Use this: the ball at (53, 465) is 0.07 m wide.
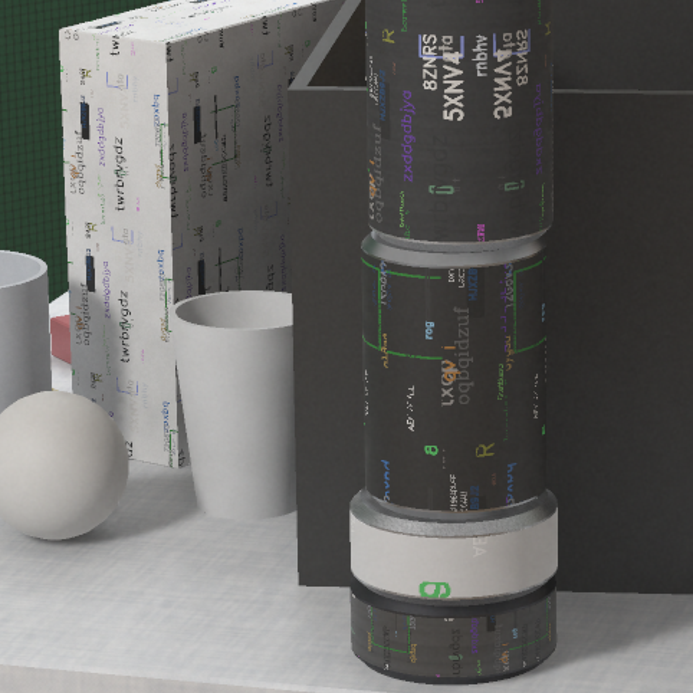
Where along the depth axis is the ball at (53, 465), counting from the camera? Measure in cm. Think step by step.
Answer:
Physical size: about 7.0 cm (from the question)
Edges: (1, 517), (106, 413)
Size in pixels = sqrt((106 - 1)^2 + (517 - 413)^2) = 148 px
Focal length: about 4060 px
Depth = focal length * physical size / size in pixels = 4060 * 7.0 / 148 = 192.0 cm
